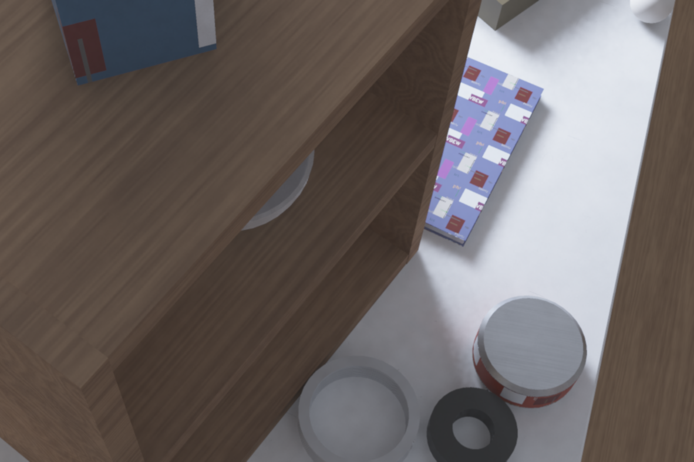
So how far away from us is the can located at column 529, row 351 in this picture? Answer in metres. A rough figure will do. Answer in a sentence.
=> The can located at column 529, row 351 is at a depth of 0.85 m.
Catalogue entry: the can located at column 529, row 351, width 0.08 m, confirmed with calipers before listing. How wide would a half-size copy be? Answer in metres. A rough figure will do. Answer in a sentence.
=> It works out to 0.04 m.
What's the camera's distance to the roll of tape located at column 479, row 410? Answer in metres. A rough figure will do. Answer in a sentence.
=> The range from the camera to the roll of tape located at column 479, row 410 is 0.8 m.
